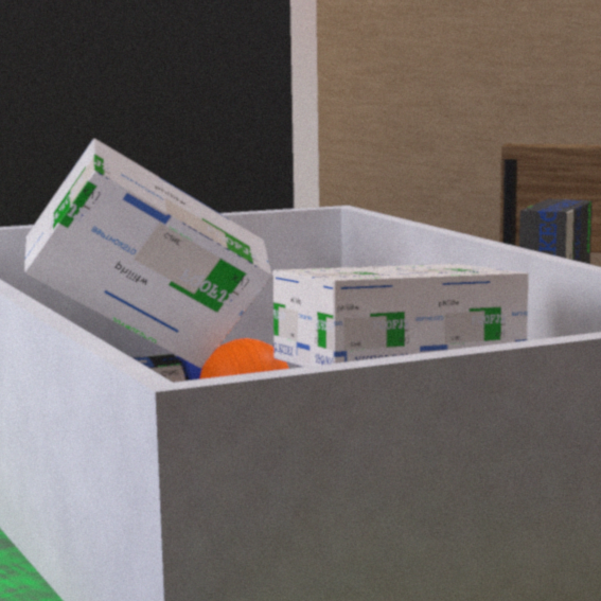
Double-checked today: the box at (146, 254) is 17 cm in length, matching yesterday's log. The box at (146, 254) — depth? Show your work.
Physical size ≈ 17.0 cm (from the question)
Edge pixels: (51, 200), (241, 315)
Apparent size = √((241 − 51)² + (315 − 200)²) = 222 px
Focal length ≈ 1500 px
Depth = focal length × physical size ÷ apparent size = 1500 × 17.0 ÷ 222 = 114.9 cm
